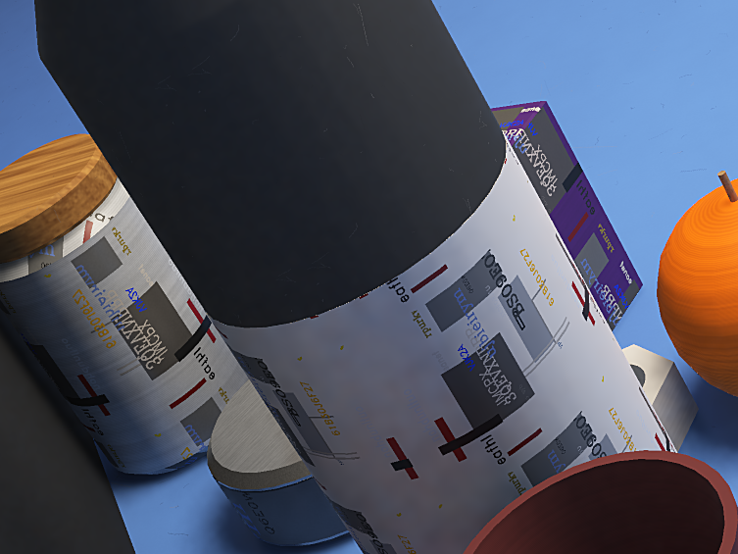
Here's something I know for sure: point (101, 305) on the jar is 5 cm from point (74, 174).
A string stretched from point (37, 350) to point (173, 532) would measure 9 cm.
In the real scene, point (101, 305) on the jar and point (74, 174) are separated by 5 cm, point to point.
